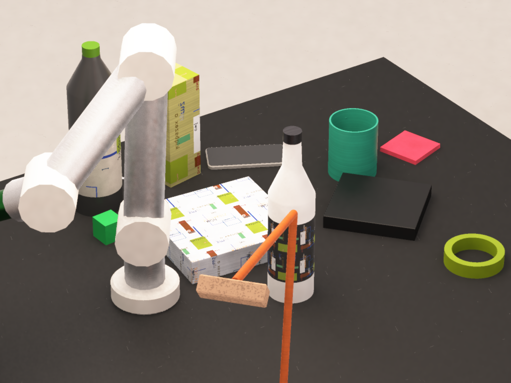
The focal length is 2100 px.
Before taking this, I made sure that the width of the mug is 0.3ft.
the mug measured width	0.3ft.
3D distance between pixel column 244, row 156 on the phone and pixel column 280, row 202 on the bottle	1.7ft.
